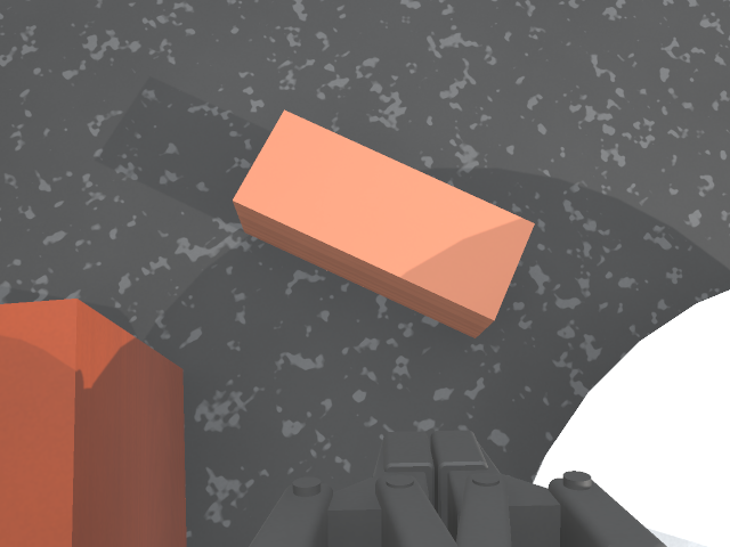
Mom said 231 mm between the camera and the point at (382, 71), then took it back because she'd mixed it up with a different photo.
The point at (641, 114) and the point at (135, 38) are 165 mm apart.
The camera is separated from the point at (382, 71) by 222 mm.
